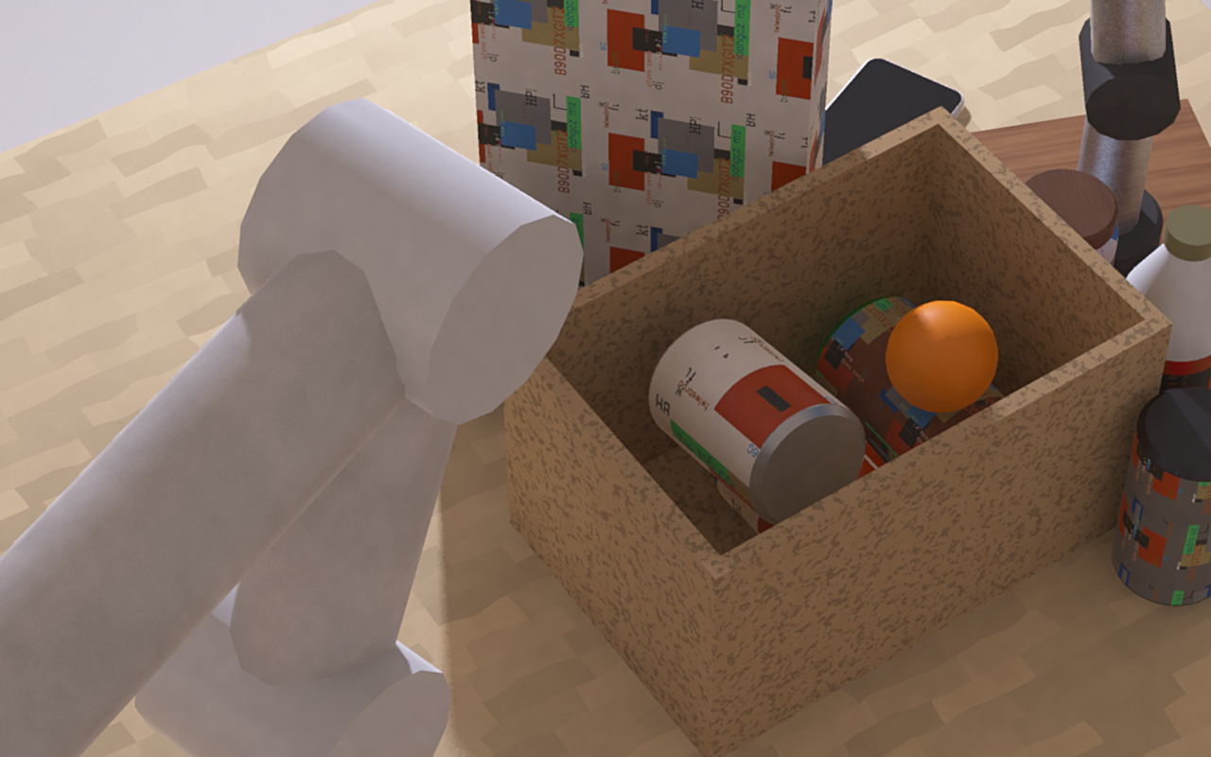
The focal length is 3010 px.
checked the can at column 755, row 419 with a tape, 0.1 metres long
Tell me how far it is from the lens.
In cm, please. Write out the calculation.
Actual span ≈ 10.0 cm (your figure)
Endpoints: (671, 345), (836, 490)
Span in the image = √((836 - 671)² + (490 - 345)²) = 220 px
Depth = focal length × actual span / span in the image = 3010 × 10.0 / 220 = 136.8 cm
